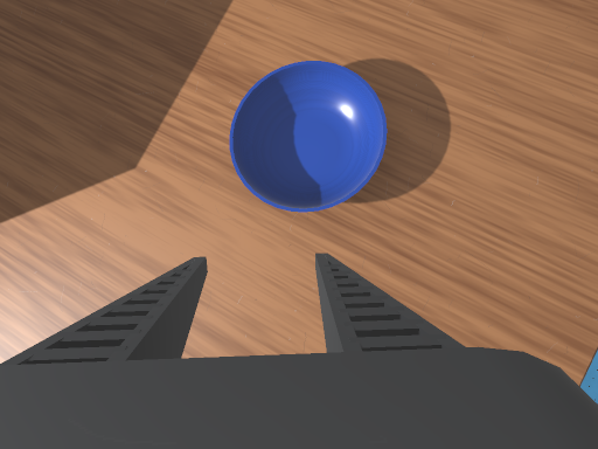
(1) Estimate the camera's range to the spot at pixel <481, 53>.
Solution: 364 mm
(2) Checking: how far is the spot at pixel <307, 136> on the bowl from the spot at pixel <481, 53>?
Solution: 175 mm
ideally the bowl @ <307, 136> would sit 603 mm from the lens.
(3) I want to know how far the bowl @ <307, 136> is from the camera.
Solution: 376 mm
